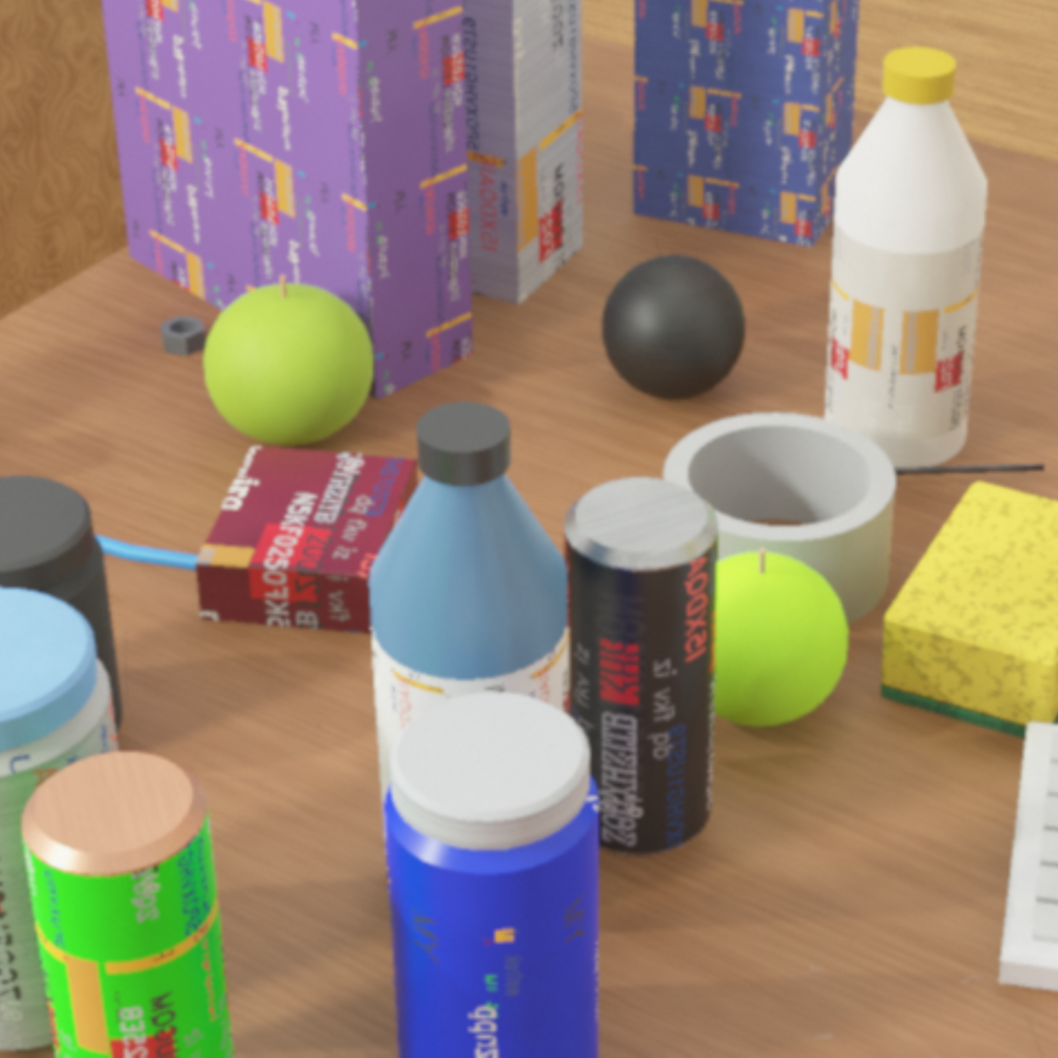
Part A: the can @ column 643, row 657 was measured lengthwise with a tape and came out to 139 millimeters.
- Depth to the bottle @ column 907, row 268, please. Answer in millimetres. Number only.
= 1108
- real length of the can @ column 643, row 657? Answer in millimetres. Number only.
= 139
